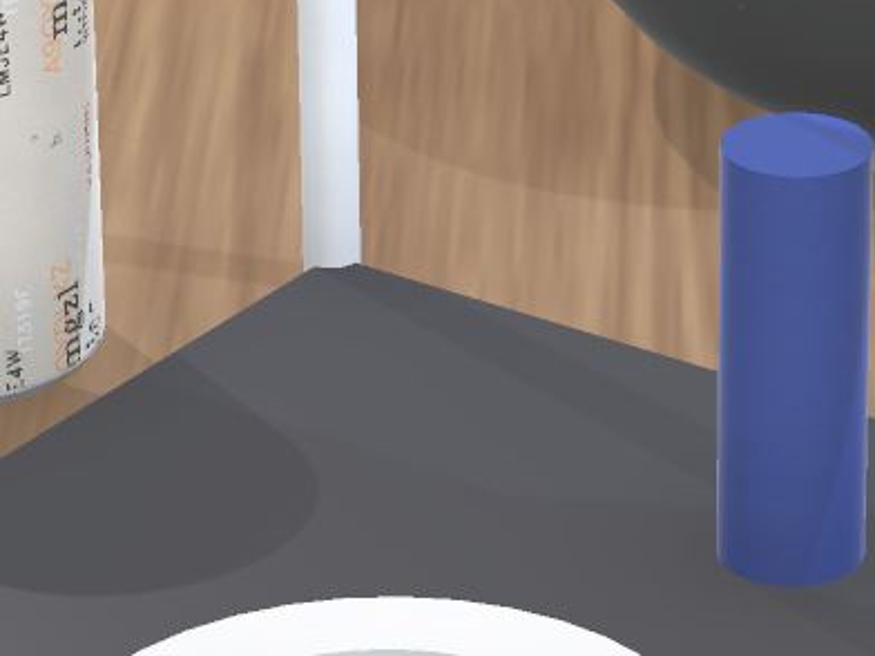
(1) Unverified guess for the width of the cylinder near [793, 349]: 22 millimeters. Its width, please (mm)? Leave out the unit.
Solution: 28
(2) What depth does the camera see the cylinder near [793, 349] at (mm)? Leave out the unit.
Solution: 1110
